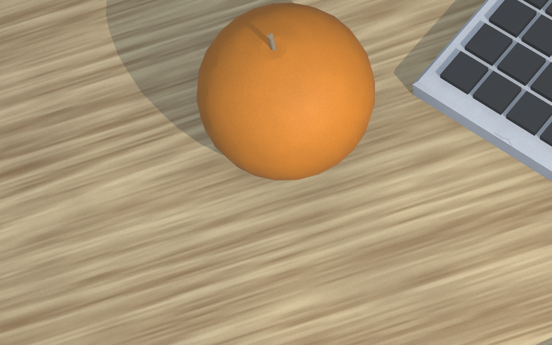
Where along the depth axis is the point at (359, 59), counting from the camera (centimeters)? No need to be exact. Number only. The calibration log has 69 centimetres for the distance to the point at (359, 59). 69
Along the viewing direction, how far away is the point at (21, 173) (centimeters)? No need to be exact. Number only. 75
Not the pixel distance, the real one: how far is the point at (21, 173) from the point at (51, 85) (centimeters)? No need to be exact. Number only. 5
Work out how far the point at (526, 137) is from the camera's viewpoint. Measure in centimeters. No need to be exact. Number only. 71
